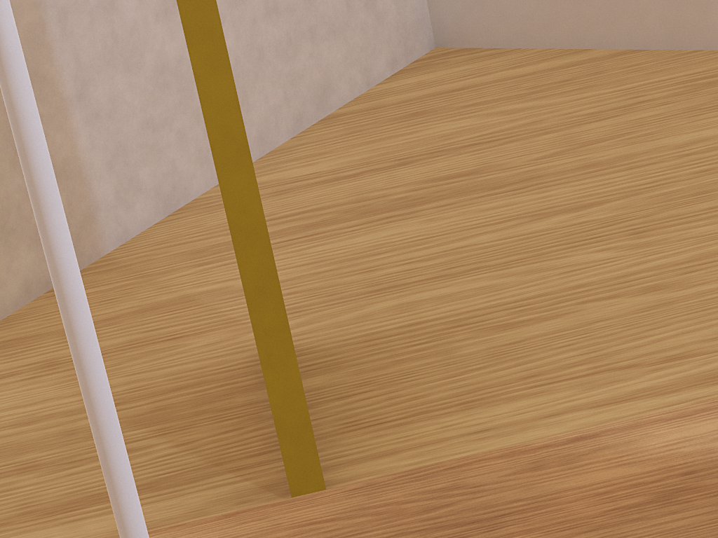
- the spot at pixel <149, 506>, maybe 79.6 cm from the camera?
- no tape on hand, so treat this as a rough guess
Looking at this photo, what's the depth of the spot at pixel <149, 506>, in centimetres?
Measured from the camera, the spot at pixel <149, 506> is 305.1 cm away.

